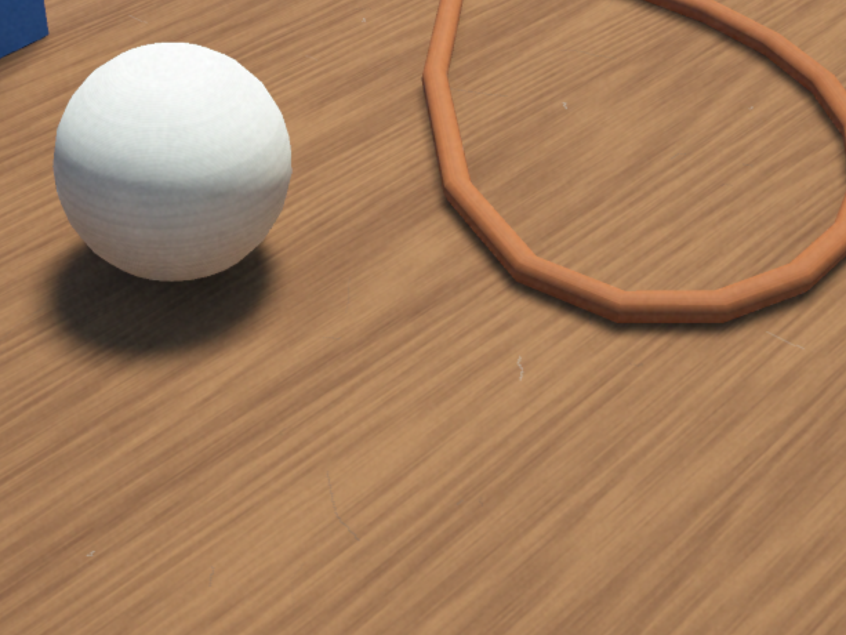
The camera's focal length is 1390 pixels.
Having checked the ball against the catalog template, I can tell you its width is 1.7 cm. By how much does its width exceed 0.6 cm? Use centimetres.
1.1
